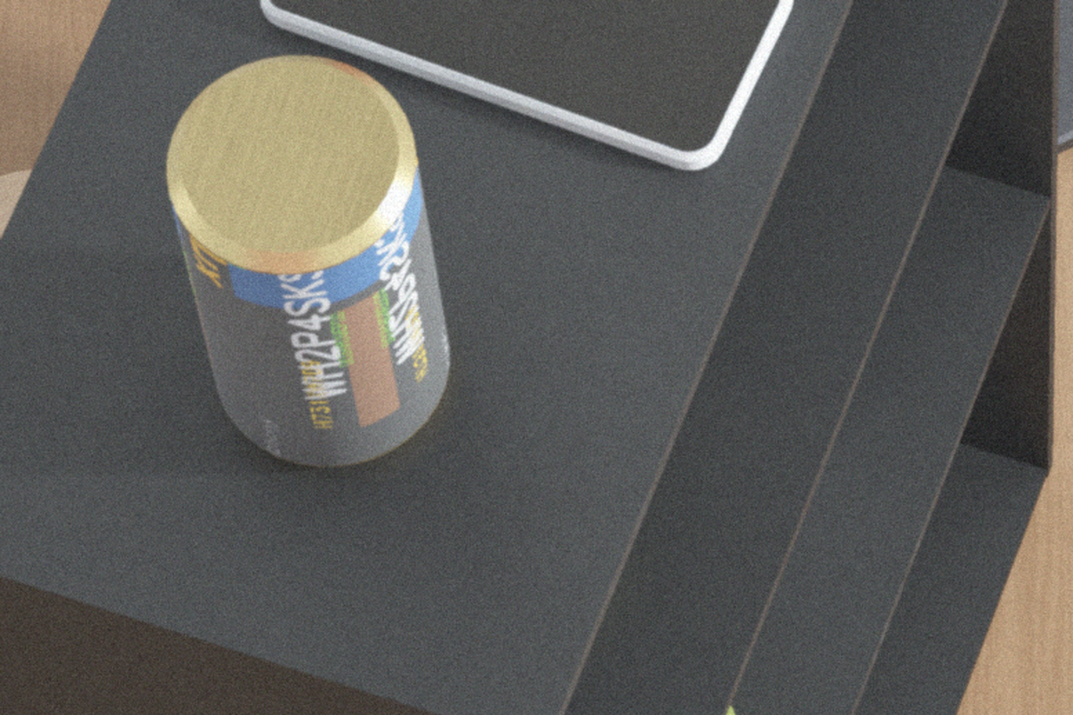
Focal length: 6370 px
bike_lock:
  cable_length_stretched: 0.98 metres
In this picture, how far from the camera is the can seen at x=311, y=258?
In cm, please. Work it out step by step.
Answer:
True span: about 6.4 cm
Edges: (191, 281), (429, 241)
Span in the image = sqrt((429 - 191)^2 + (281 - 241)^2) = 241 px
Distance from the camera = focal length * true span / span in the image = 6370 * 6.4 / 241 = 169.2 cm
